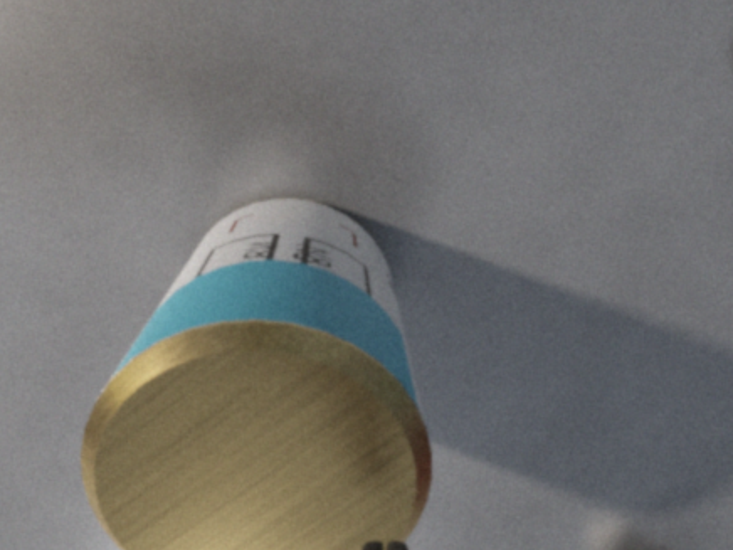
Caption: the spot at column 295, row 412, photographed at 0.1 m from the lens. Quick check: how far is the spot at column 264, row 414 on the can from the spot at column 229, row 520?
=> ~0.023 m
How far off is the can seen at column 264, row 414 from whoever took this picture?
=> ~0.1 m
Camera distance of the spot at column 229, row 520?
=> ~0.107 m
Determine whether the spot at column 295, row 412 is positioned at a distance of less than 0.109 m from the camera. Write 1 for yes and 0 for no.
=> 1
